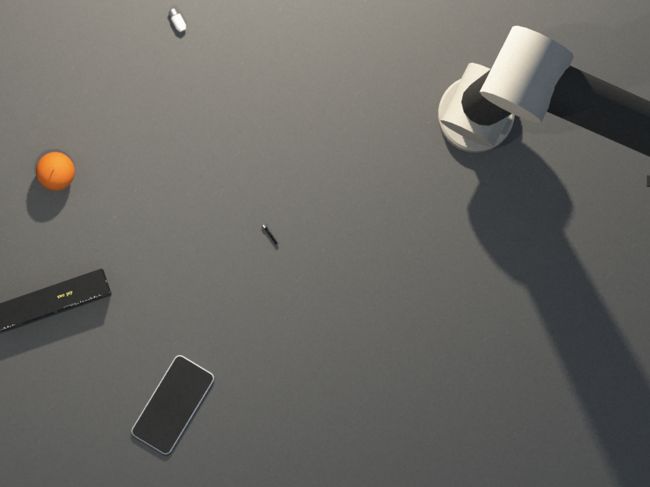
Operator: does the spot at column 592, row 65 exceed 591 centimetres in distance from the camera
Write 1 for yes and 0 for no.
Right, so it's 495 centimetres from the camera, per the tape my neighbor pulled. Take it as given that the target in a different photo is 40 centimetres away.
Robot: 0
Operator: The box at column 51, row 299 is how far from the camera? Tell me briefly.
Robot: 486 centimetres from the camera.
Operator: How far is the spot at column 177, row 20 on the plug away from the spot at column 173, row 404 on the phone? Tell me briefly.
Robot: Straight line: 82 centimetres.
